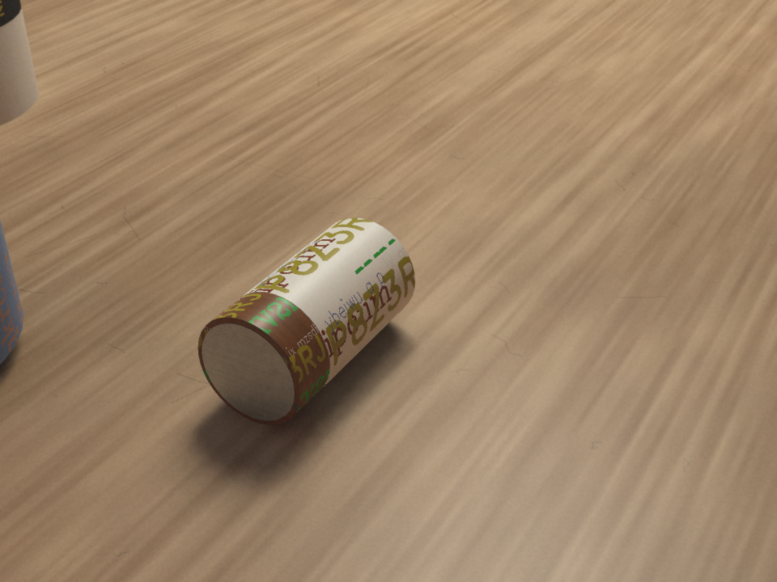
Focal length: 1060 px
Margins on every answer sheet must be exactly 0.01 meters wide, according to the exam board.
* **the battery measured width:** 0.03 meters
